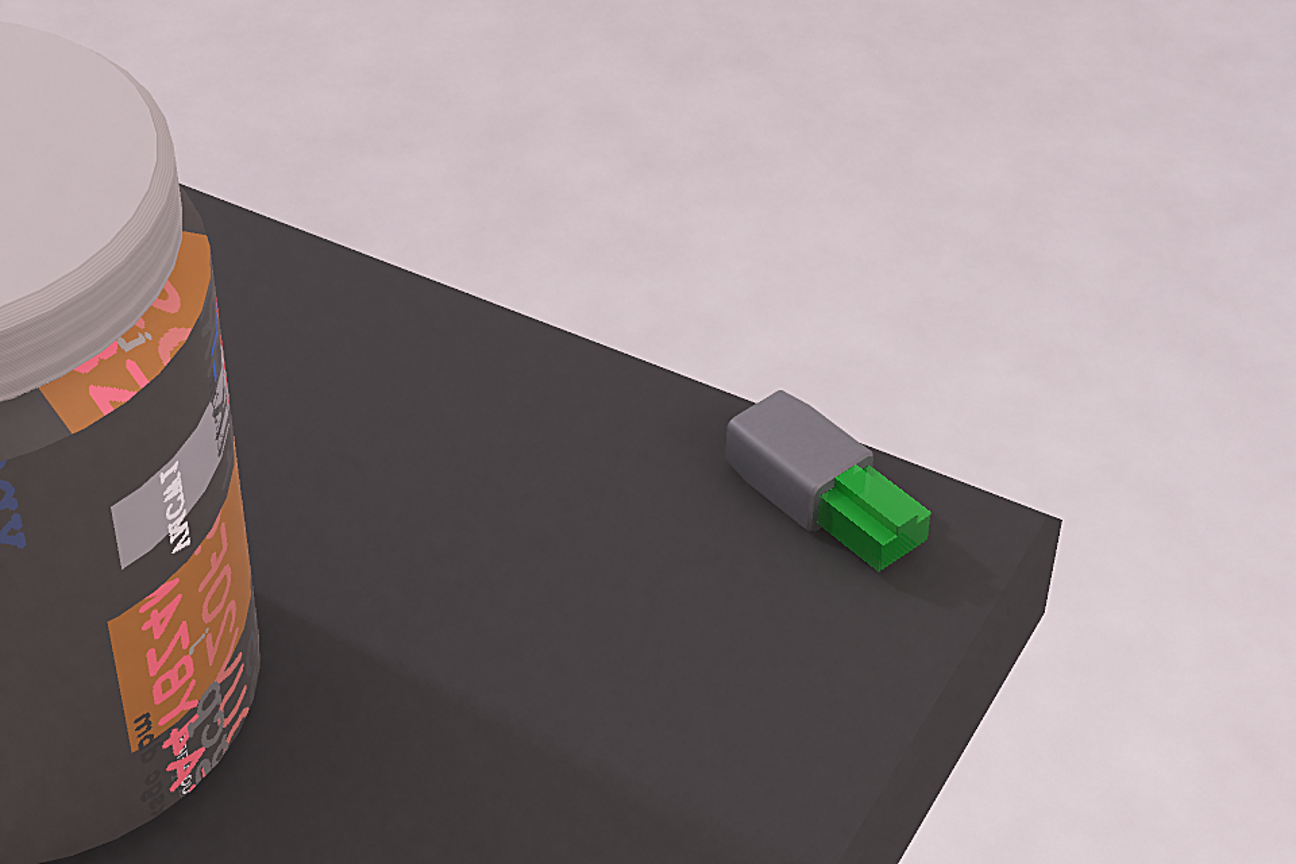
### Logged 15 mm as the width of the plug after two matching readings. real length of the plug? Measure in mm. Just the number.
33

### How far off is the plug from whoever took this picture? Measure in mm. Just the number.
374

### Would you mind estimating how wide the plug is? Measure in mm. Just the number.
15

